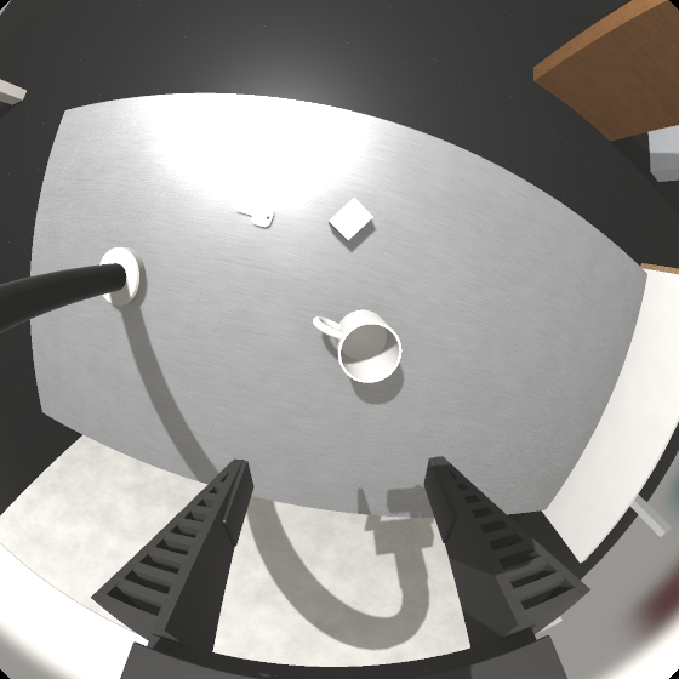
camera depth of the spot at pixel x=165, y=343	397 millimeters
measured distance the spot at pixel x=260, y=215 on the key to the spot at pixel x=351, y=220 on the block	120 millimeters
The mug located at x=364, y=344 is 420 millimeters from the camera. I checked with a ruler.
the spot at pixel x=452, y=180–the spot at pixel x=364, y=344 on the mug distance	279 millimeters
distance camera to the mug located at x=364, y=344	420 millimeters
